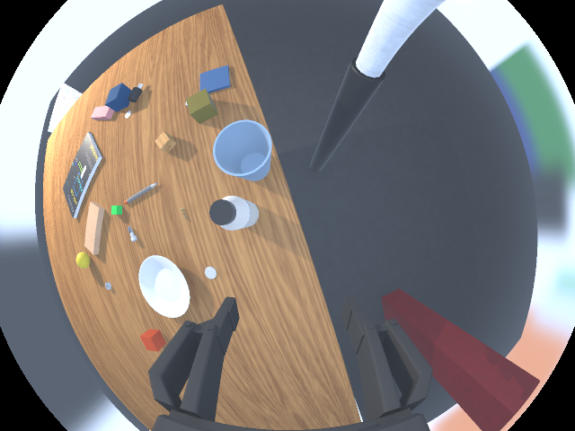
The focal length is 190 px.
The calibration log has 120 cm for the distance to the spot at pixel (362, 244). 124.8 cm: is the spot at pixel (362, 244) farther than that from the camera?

No.

